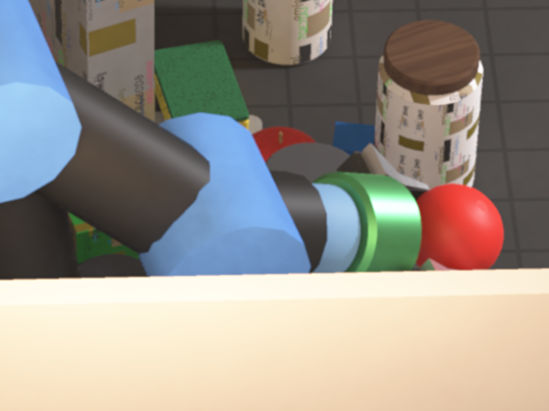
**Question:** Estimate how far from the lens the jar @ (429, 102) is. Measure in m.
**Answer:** around 2.74 meters

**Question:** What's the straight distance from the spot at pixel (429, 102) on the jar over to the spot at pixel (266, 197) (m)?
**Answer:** around 0.51 meters

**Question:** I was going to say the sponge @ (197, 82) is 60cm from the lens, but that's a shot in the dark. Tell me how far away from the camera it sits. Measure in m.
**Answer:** around 2.89 meters

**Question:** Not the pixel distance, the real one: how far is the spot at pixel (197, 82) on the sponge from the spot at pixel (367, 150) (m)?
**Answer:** around 0.49 meters

